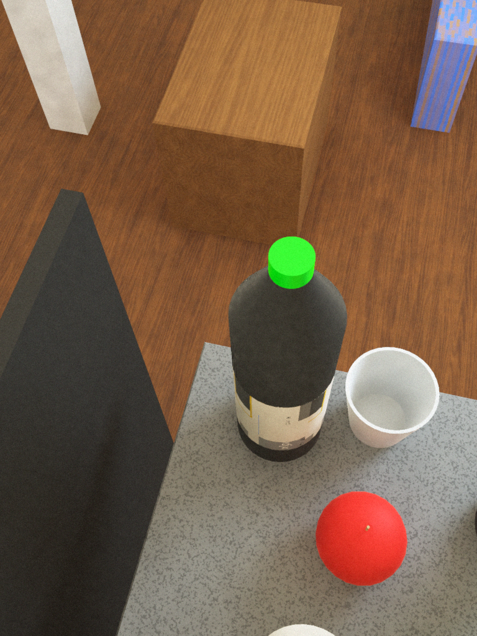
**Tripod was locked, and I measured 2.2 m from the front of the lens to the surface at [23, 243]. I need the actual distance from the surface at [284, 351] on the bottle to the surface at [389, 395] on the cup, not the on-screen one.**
0.332 m.

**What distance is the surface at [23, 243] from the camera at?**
2.2 m.

